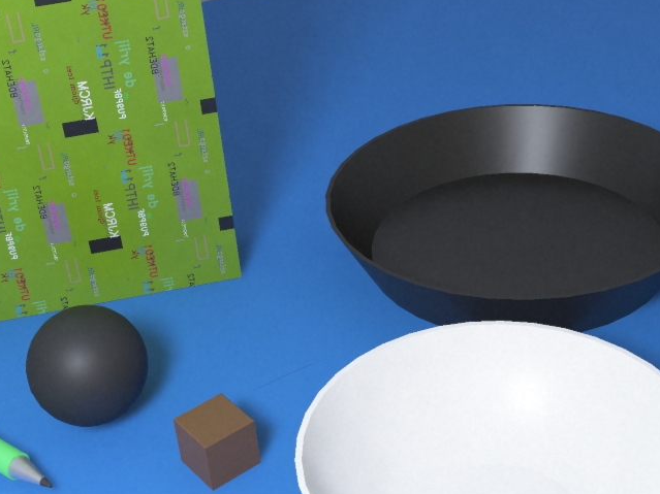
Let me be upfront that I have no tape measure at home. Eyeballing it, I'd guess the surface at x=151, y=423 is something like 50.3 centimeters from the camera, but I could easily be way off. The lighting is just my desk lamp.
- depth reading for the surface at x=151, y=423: 64.5 centimeters
